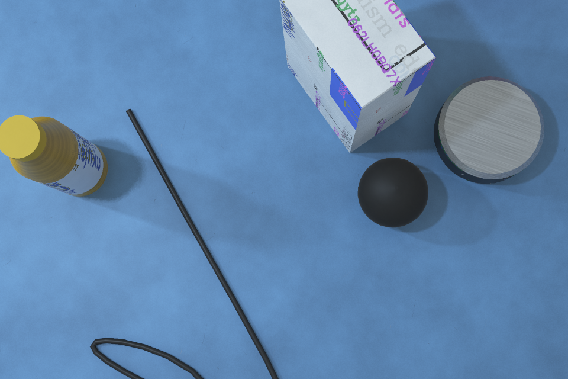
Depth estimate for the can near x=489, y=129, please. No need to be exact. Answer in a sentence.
The can near x=489, y=129 has a depth from the camera of 63 cm.
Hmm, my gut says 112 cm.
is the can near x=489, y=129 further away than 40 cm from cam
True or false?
True.
